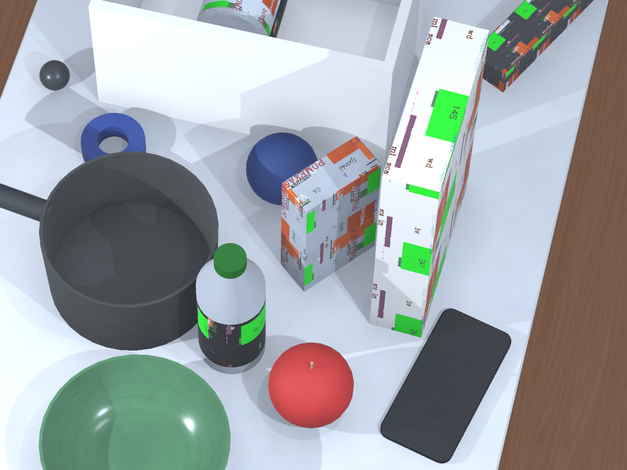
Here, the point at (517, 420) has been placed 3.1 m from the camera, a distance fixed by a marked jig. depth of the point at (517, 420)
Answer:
3.1 m
